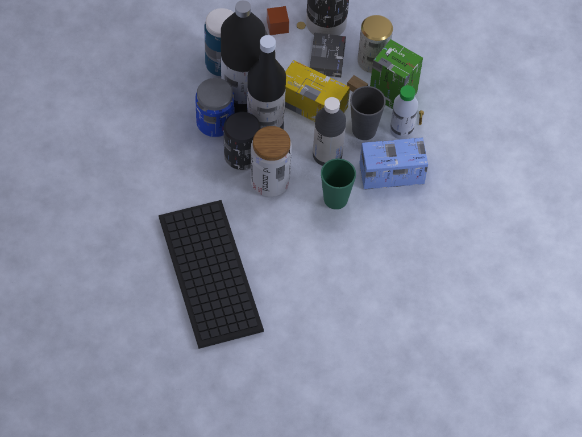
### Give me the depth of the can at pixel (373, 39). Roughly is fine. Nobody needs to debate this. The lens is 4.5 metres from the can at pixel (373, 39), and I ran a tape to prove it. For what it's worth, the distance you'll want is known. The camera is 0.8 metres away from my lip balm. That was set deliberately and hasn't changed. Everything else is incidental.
4.5 metres.

